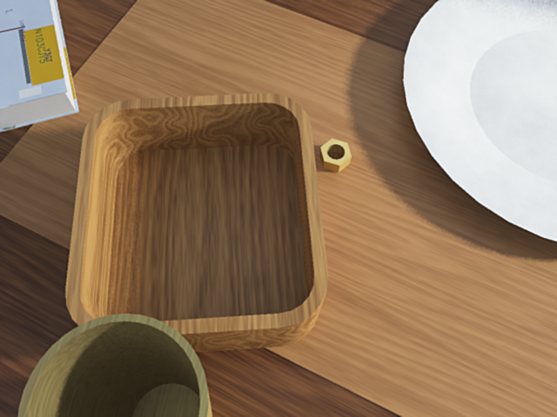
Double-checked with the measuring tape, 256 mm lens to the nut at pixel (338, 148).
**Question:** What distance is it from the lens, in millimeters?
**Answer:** 256 mm

